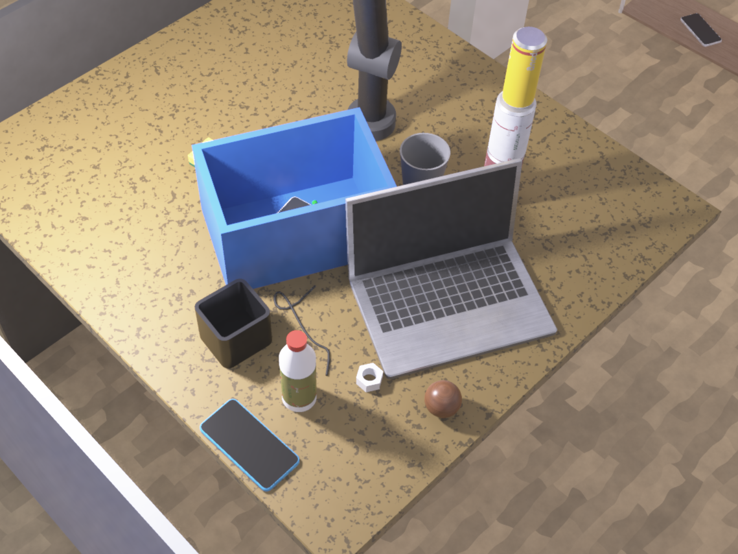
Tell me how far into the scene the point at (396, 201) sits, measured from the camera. Maybe 1.68m.
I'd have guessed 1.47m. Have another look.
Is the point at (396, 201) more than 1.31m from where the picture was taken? Yes.
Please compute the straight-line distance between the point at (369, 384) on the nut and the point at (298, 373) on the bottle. Approximately 0.15m.
